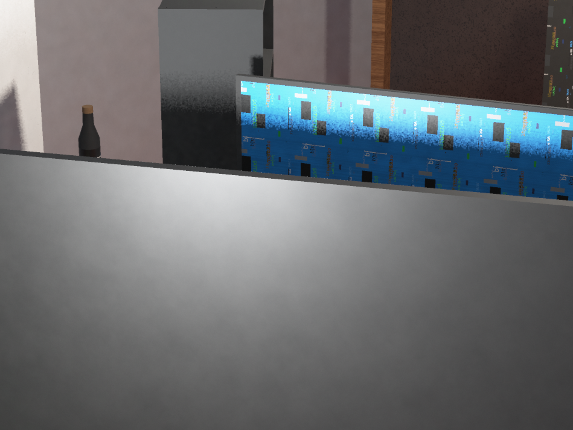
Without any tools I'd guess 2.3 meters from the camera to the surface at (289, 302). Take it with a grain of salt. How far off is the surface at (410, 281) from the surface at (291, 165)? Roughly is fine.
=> They're about 0.4 meters apart.
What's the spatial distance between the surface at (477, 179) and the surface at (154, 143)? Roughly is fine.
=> Close to 3.8 meters.
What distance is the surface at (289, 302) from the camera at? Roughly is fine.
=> I'd say 2 meters.
